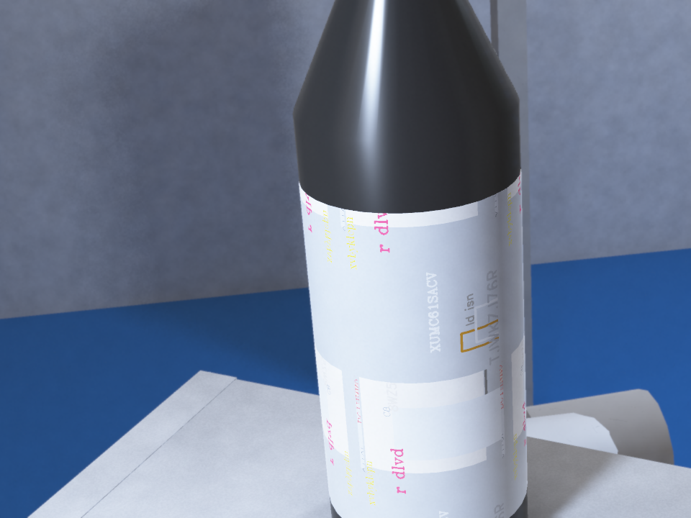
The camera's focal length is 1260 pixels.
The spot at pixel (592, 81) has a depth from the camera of 374cm.
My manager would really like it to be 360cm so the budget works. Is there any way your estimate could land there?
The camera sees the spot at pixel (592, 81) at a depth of 374cm.
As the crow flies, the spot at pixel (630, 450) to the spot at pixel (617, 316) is 262cm.
